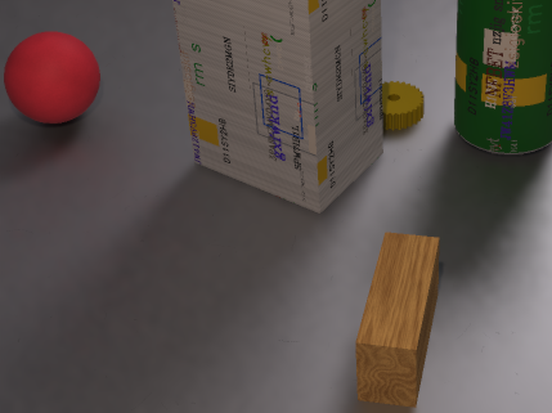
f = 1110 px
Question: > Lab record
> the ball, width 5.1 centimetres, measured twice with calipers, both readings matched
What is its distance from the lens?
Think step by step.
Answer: Physical span ≈ 5.1 cm (from the question)
Endpoints: (9, 56), (94, 98)
Span in the image = √((94 − 9)² + (98 − 56)²) = 95 px
Distance = focal length × physical span / span in the image = 1110 × 5.1 / 95 = 59.6 cm
